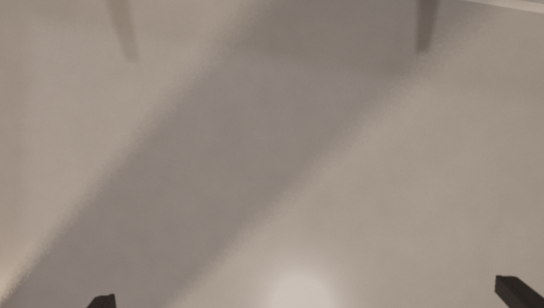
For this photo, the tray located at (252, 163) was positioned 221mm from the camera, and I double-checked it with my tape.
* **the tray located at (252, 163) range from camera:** 221mm
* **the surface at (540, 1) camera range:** 174mm
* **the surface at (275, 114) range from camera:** 216mm
